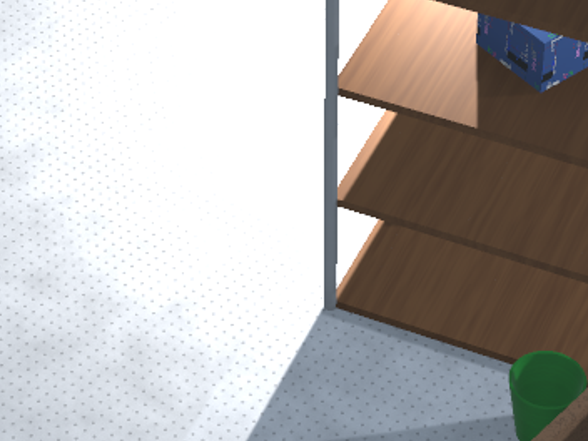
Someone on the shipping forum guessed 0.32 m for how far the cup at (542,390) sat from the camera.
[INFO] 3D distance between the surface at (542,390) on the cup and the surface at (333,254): 0.24 m
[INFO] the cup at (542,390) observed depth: 2.26 m
